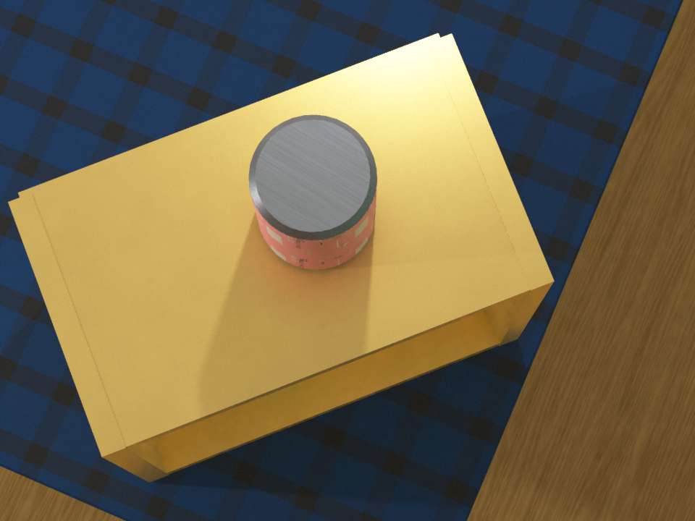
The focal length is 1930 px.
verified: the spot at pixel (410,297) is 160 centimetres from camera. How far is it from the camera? I'll go with the given 160 centimetres.
